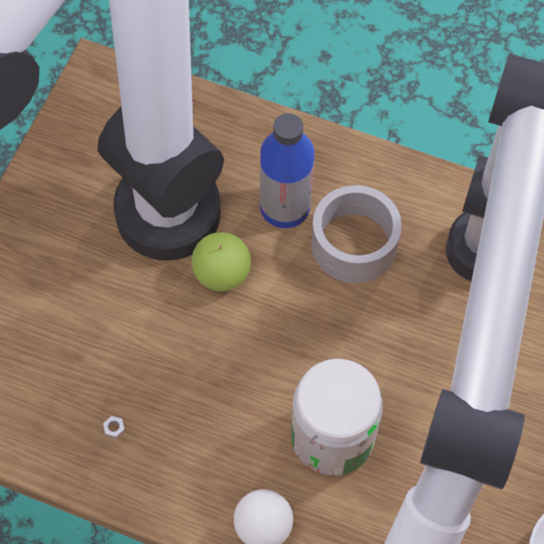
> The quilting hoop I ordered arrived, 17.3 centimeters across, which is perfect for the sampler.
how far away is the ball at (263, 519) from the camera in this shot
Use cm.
118.7
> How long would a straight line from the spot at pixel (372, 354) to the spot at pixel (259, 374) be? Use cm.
12
